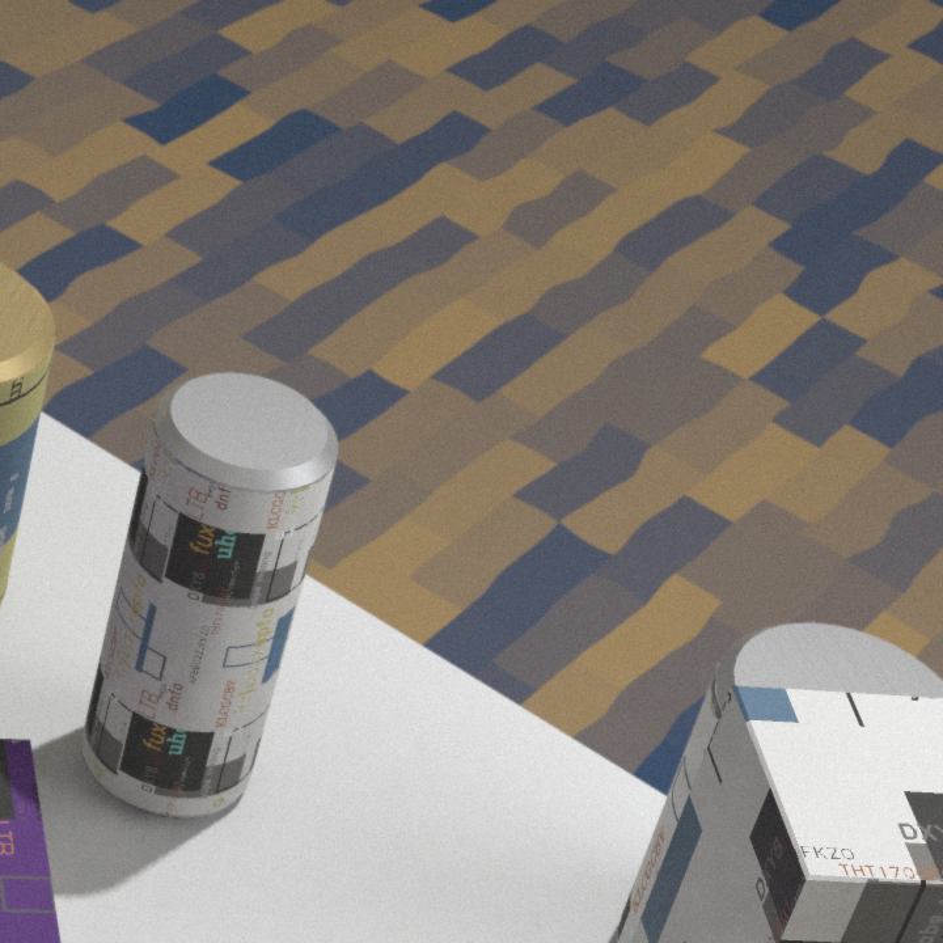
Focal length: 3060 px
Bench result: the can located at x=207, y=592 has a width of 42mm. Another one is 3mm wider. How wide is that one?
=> 45mm
